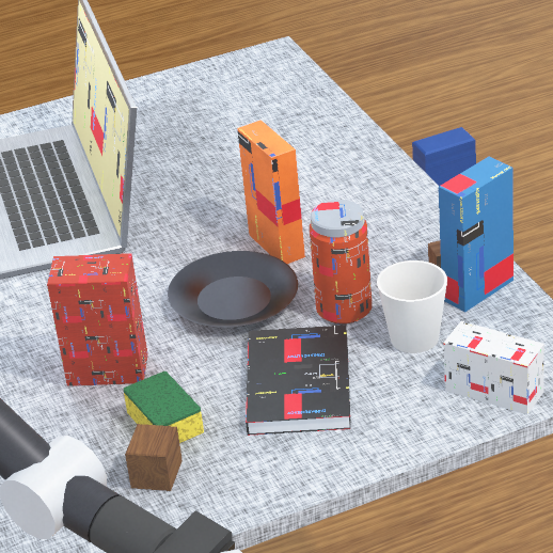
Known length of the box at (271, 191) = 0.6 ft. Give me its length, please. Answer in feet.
0.6

